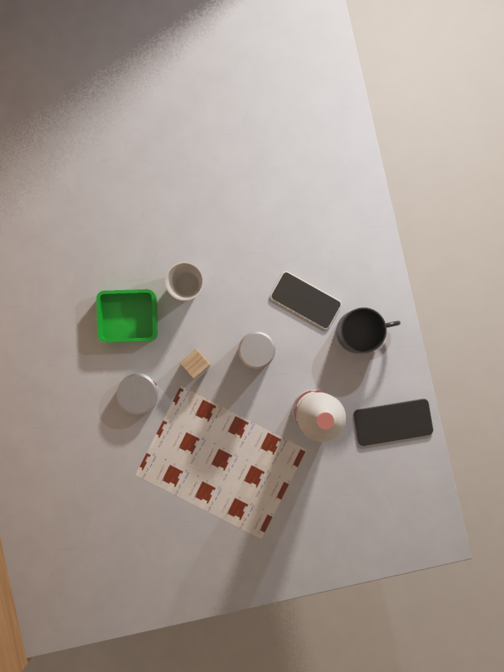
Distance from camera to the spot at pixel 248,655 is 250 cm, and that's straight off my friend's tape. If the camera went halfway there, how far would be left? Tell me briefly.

That comes to 125 cm.

